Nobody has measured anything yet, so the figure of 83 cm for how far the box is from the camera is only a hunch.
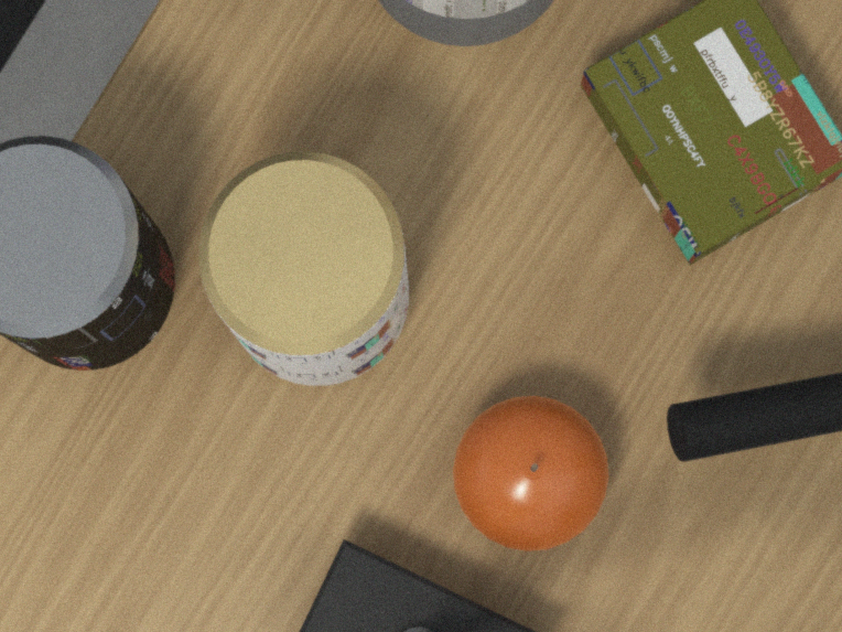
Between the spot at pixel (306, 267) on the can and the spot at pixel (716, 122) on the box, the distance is 19.2 cm.
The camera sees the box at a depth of 80.2 cm.
